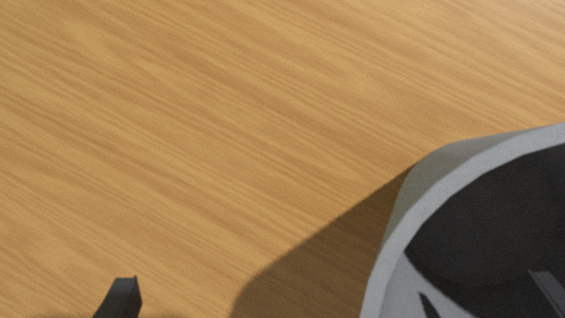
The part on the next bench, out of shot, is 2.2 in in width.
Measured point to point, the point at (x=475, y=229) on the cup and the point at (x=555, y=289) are 2.5 in apart.
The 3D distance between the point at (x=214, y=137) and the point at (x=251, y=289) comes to 2.4 in.
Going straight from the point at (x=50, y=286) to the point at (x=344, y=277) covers 4.9 in.
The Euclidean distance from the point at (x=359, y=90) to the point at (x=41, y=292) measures 6.2 in.
